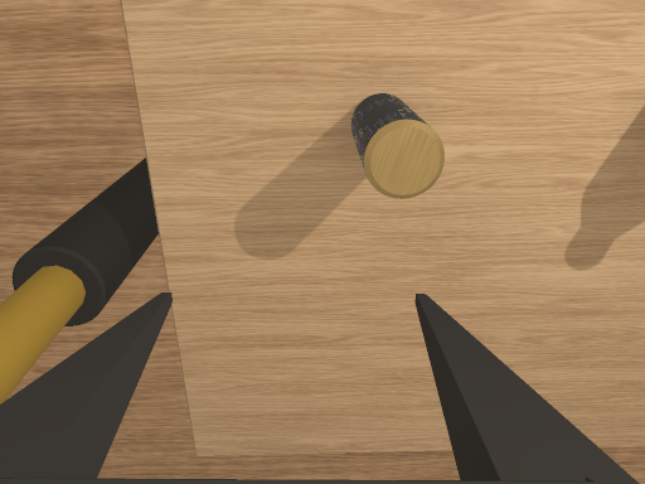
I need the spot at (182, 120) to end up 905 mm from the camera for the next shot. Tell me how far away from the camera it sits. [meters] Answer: 0.436 metres
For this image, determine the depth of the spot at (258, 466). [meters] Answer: 1.463 metres
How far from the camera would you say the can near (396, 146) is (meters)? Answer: 0.313 metres
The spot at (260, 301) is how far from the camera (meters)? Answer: 0.513 metres
